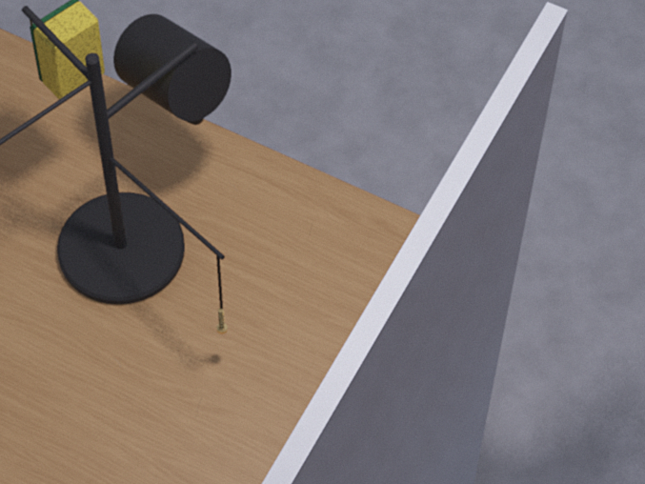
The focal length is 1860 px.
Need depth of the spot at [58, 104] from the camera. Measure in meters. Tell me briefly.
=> Roughly 1.78 m.
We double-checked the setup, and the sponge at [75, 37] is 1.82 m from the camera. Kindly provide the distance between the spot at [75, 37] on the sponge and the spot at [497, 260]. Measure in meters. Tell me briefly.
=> It comes to 0.49 m.
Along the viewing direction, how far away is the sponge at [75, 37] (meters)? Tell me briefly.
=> The depth is 1.82 m.
